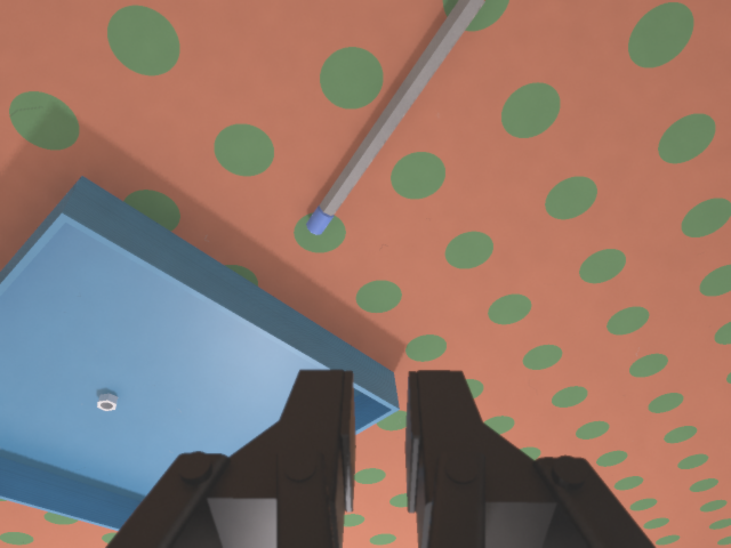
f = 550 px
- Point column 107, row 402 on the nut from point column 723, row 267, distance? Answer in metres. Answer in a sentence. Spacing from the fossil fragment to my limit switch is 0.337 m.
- The segment joining point column 107, row 402 on the nut and point column 723, row 267 has a length of 0.348 m.
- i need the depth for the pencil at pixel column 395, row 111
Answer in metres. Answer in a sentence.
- The camera is separated from the pencil at pixel column 395, row 111 by 0.211 m.
